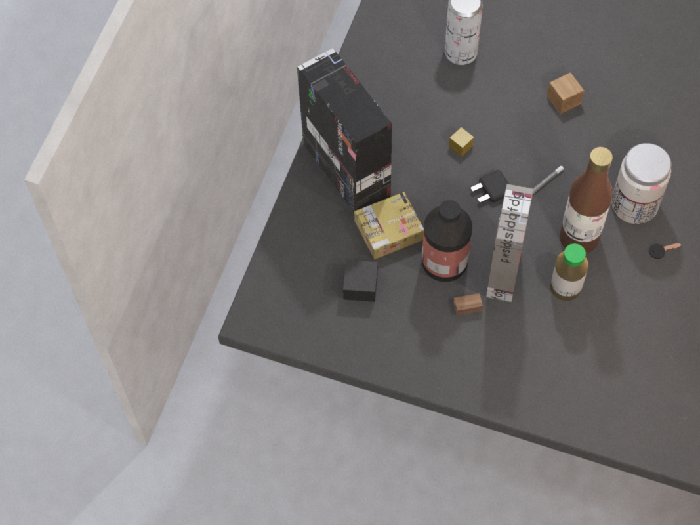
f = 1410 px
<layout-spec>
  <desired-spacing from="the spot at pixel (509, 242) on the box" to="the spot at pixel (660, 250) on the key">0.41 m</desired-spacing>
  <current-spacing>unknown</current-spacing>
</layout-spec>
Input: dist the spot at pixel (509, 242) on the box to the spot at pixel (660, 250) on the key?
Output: 0.31 m
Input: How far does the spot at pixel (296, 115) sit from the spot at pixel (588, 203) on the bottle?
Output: 1.11 m
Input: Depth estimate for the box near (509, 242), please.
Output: 1.92 m
